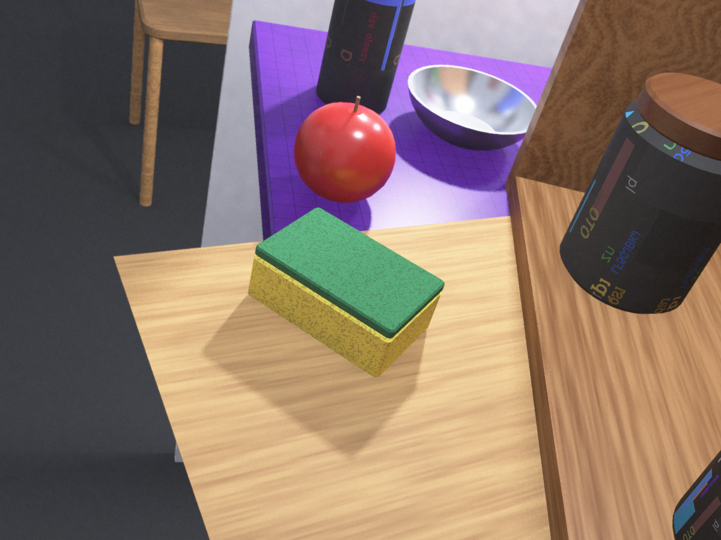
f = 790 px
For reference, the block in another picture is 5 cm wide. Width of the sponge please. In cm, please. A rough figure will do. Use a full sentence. Width-wise, the sponge comes in at 7 cm.
